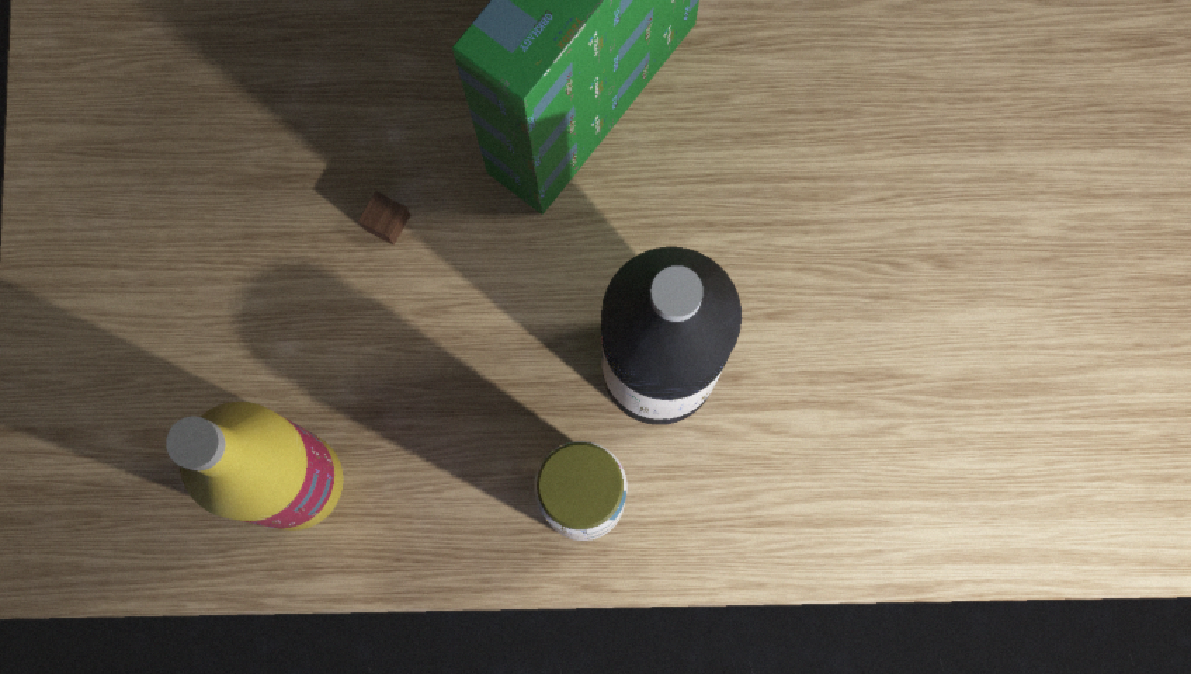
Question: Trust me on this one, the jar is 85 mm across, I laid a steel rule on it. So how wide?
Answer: 85 mm

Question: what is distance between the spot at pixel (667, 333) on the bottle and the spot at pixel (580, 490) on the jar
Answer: 225 mm

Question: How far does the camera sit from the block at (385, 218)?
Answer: 1671 mm

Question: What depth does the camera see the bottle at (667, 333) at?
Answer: 1299 mm

